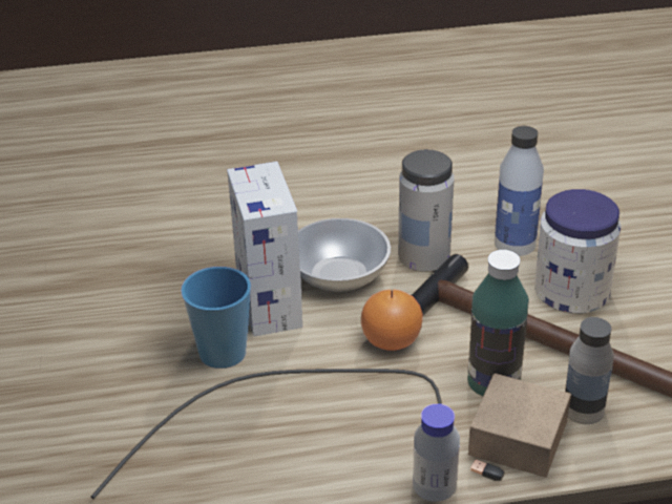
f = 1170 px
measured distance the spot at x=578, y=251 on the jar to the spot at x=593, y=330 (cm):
15.4
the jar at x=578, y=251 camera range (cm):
125.9
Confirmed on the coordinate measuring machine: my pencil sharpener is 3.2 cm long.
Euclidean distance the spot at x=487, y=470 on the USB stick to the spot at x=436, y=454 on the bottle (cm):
8.2
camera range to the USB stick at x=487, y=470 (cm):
112.1
